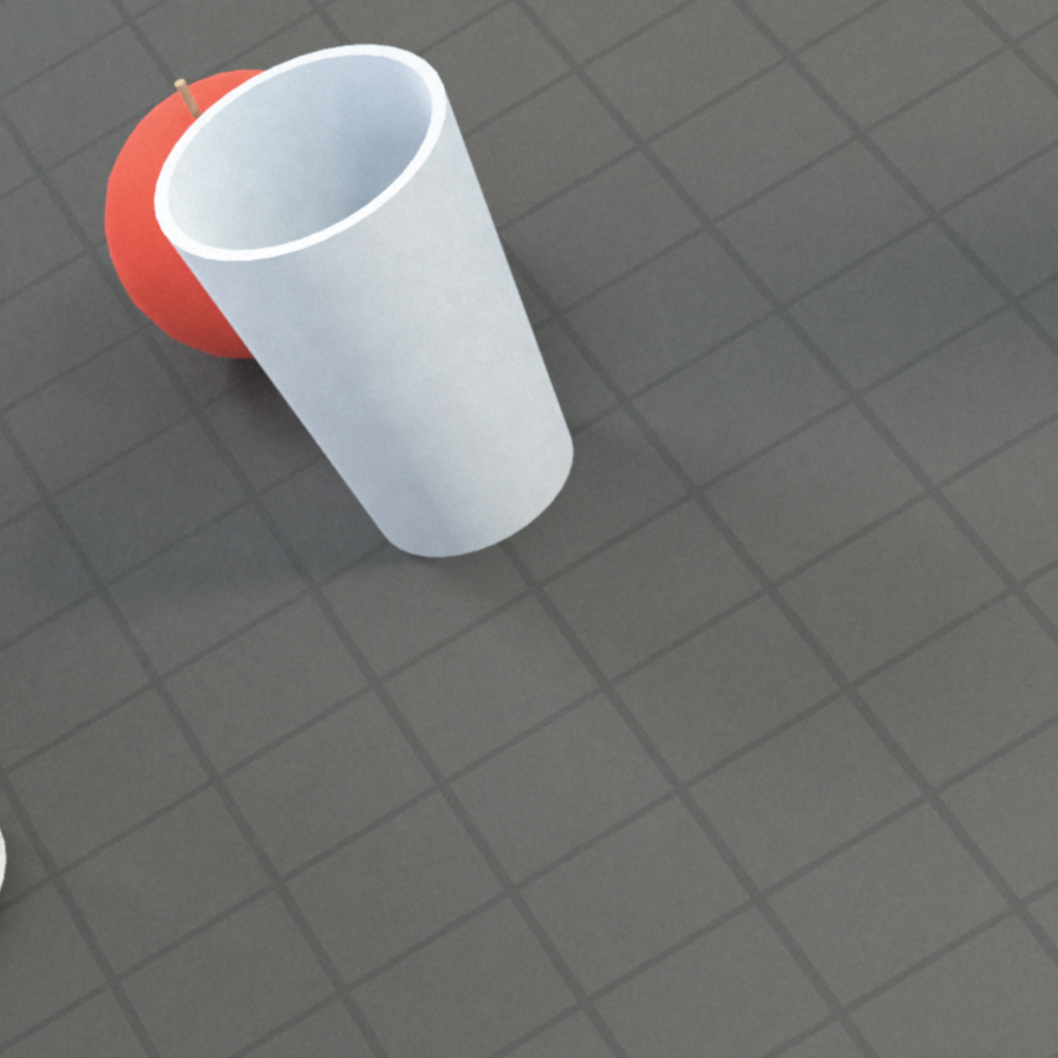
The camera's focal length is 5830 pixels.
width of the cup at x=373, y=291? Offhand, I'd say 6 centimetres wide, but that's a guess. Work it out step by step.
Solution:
Distance ≈ 126.8 cm
Endpoints: (252, 353), (506, 260)
Apparent span = √((506 − 252)² + (353 − 260)²) = 270 px
Physical span = distance × apparent span / focal length = 126.8 × 270 / 5830 = 5.9 cm
